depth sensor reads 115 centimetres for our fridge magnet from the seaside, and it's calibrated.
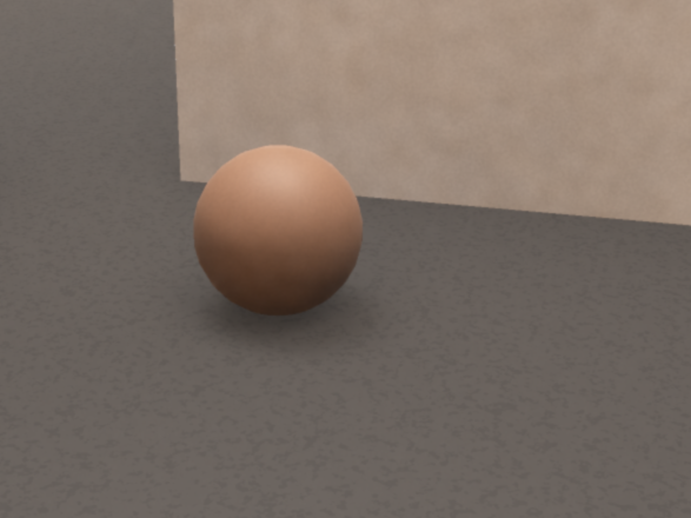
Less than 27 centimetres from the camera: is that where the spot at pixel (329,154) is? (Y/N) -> N
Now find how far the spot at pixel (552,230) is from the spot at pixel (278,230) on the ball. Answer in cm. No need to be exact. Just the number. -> 10
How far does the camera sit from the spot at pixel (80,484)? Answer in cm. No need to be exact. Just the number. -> 21
